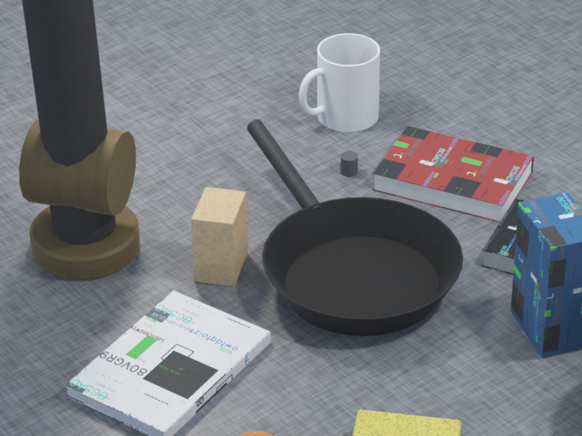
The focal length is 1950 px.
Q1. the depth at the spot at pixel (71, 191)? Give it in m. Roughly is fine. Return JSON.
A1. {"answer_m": 2.3}

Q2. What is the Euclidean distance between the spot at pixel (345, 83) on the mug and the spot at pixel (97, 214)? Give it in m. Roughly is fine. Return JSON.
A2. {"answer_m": 0.4}

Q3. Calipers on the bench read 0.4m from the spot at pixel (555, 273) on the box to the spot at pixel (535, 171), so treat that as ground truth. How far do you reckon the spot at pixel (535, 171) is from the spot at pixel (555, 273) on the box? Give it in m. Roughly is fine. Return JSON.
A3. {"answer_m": 0.4}

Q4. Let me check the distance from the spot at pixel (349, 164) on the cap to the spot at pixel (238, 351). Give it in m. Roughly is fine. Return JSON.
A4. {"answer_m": 0.4}

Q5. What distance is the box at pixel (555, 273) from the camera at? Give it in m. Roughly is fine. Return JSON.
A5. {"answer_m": 2.2}

